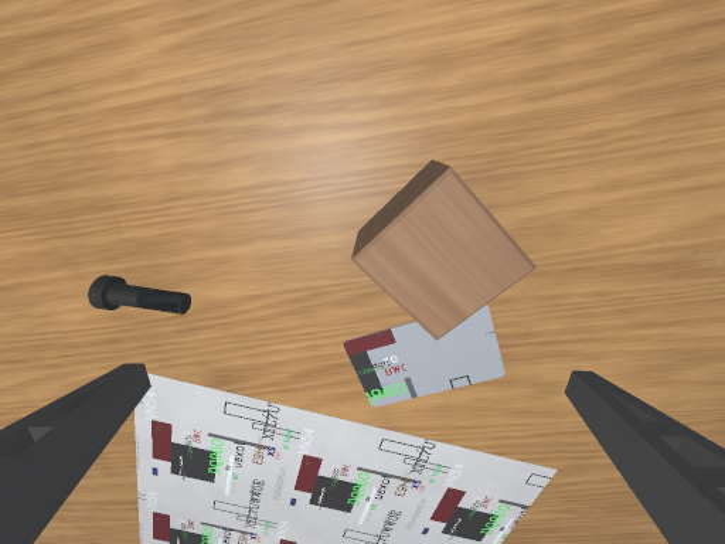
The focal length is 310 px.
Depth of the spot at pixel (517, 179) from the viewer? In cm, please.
~14.7cm
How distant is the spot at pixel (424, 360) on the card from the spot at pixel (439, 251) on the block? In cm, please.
~9.5cm
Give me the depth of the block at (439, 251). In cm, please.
~11.6cm
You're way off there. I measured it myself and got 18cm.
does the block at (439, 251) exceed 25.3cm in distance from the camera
no
